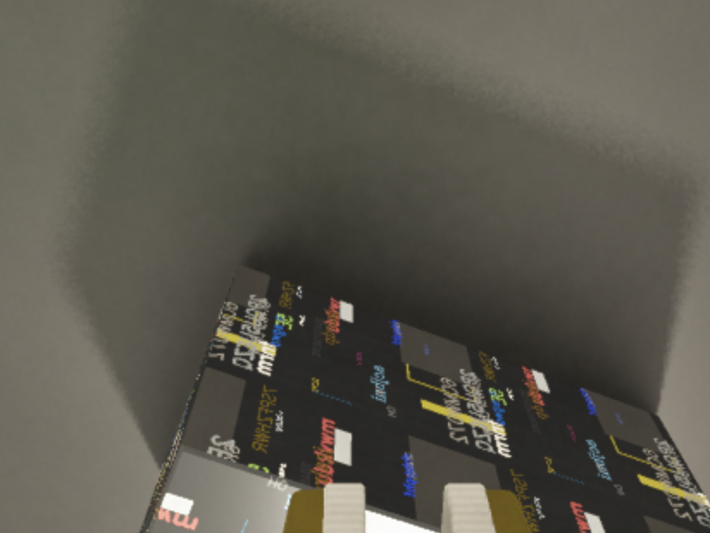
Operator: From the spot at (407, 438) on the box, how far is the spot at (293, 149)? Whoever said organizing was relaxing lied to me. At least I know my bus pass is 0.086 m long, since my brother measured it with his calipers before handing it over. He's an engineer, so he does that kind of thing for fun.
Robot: roughly 0.08 m
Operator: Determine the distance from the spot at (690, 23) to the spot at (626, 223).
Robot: roughly 0.06 m
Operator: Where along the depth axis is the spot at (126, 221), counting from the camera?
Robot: roughly 0.23 m
